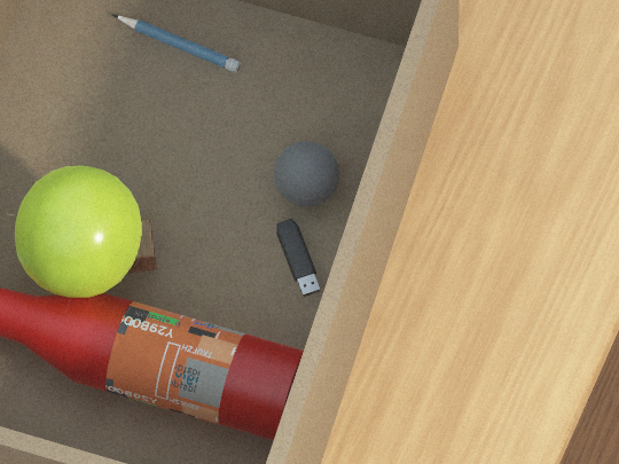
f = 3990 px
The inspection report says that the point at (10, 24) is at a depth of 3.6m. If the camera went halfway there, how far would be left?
Going by the figure you gave, it's 1.8m.
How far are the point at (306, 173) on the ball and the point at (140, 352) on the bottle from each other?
I get 0.22m.
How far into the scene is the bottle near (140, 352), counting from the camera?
3.4m from the camera.
